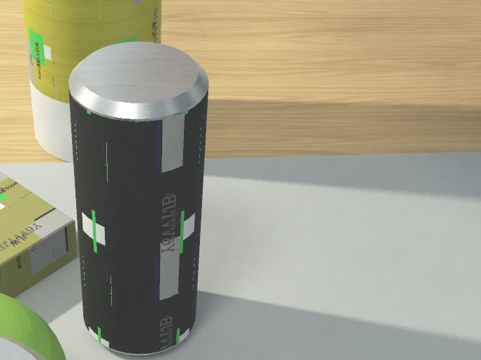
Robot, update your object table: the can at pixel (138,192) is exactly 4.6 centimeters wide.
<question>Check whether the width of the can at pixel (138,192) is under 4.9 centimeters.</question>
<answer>yep</answer>
